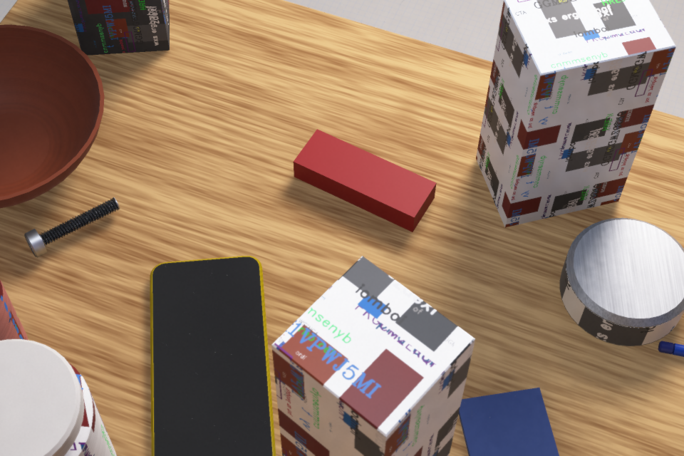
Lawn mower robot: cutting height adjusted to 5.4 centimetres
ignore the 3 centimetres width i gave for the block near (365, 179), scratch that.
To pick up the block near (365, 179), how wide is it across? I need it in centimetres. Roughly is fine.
4 centimetres.
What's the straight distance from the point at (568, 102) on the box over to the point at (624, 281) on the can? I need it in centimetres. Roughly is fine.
13 centimetres.
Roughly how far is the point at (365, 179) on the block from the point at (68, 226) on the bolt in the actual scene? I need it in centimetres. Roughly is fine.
21 centimetres.
